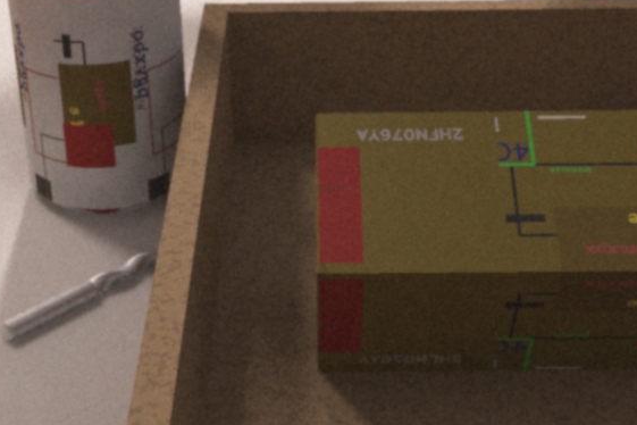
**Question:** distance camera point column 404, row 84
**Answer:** around 660 mm

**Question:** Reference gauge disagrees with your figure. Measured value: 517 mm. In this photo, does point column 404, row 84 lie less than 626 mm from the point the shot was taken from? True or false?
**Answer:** true

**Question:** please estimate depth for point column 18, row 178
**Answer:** around 511 mm

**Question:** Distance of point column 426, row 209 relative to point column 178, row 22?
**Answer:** around 145 mm

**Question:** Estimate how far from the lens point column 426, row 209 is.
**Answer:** around 371 mm

